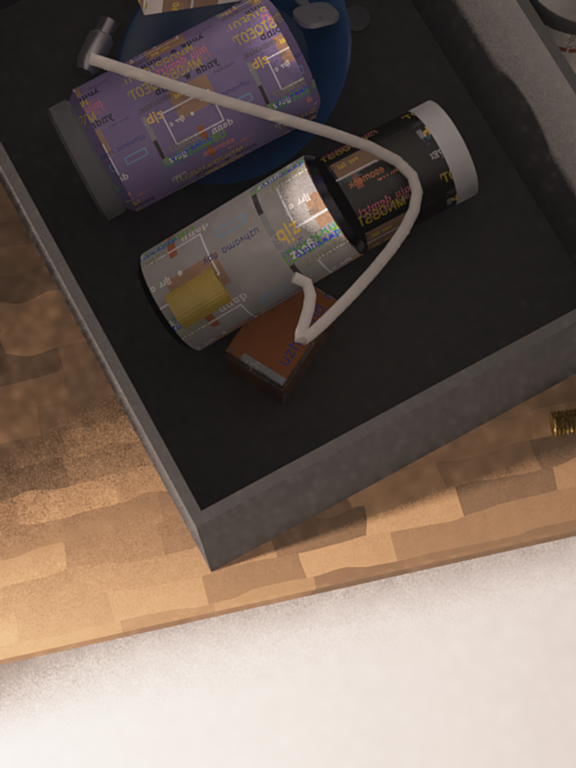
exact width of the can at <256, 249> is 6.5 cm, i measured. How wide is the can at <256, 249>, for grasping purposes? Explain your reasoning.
True size ≈ 6.5 cm (your figure)
Answer: 6.5 cm
